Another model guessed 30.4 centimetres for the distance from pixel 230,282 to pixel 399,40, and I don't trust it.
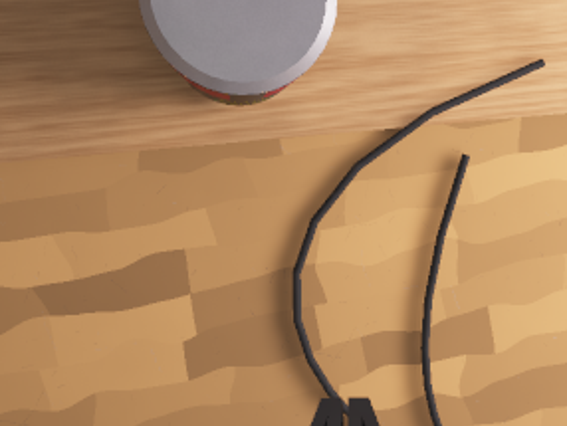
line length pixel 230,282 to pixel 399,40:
15.3 centimetres
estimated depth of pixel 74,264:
37.6 centimetres
